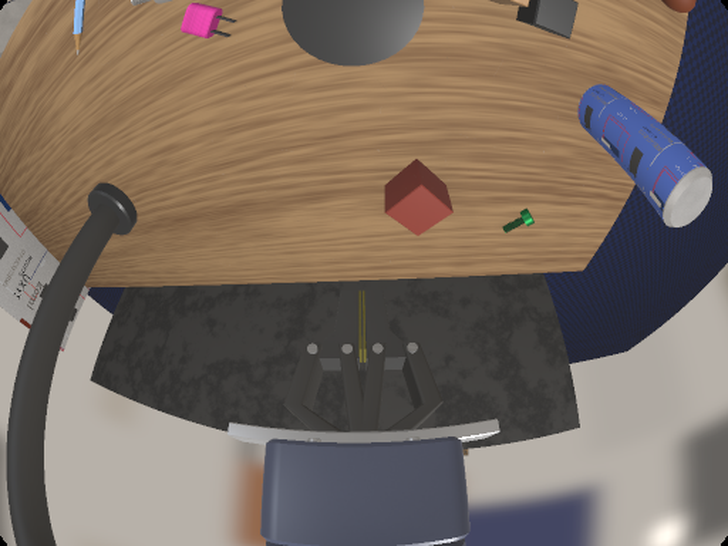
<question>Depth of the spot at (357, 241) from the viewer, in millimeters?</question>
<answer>336mm</answer>
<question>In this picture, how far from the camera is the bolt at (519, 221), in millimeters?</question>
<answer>276mm</answer>
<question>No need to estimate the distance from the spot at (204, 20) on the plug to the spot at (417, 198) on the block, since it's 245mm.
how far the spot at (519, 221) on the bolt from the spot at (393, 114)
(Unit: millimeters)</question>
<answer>195mm</answer>
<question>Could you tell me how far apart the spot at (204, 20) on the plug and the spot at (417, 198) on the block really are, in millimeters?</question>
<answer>245mm</answer>
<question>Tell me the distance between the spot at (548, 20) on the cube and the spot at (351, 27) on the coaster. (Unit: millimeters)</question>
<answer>147mm</answer>
